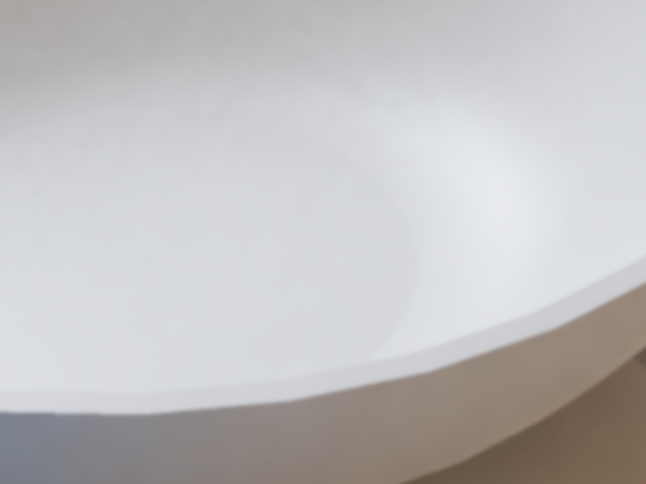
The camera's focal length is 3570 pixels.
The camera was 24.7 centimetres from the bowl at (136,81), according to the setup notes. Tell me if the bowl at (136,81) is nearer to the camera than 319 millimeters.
Yes
